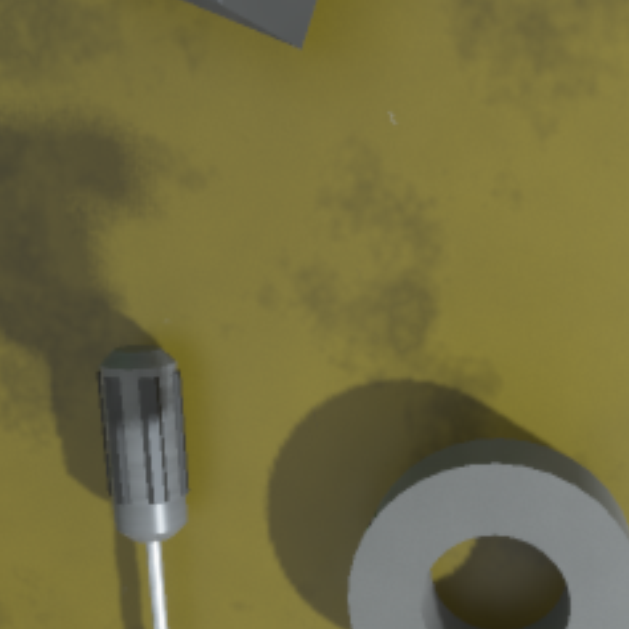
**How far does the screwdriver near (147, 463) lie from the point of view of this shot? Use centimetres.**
20.2 centimetres

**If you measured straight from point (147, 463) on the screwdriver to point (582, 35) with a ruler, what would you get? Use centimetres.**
12.5 centimetres

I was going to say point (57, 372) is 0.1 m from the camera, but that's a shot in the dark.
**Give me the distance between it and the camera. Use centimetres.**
22.1 centimetres

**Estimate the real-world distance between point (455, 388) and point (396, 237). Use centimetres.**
3.5 centimetres

